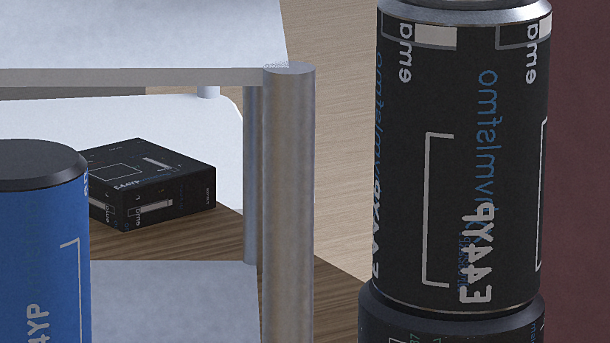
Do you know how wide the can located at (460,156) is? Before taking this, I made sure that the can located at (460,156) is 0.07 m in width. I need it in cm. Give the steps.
Real size ≈ 7.0 cm, as given
There's nothing to calculate: the width is 7.0 cm.
